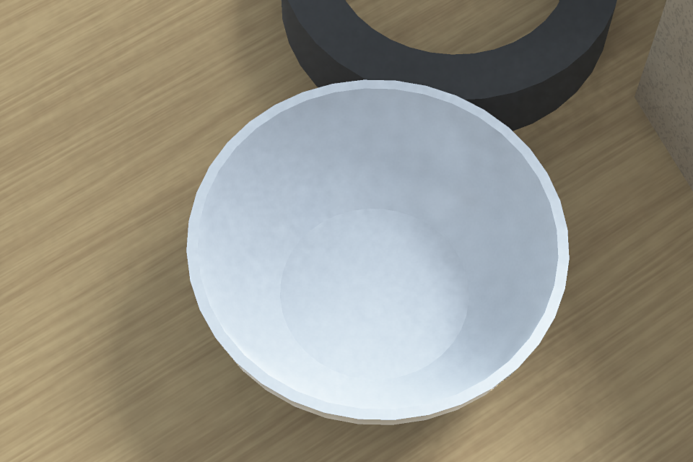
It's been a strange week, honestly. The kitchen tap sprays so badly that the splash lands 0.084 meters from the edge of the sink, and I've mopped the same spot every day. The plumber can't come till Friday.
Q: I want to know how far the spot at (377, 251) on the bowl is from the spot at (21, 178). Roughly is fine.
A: about 0.11 meters
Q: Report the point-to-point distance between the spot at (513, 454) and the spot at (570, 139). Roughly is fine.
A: about 0.11 meters
